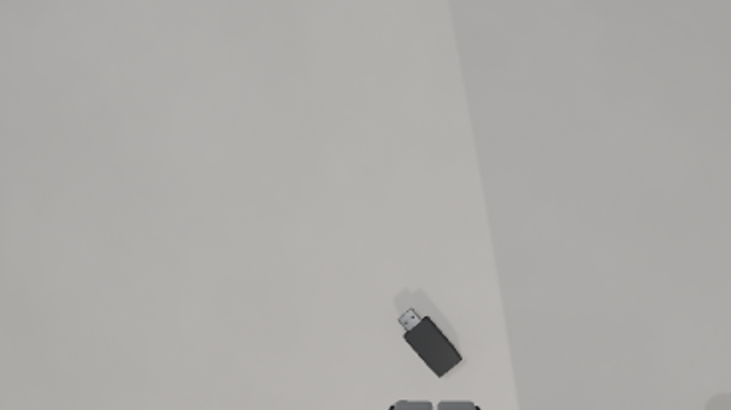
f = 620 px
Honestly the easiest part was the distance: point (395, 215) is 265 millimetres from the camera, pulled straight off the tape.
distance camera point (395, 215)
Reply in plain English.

It's 265 millimetres.

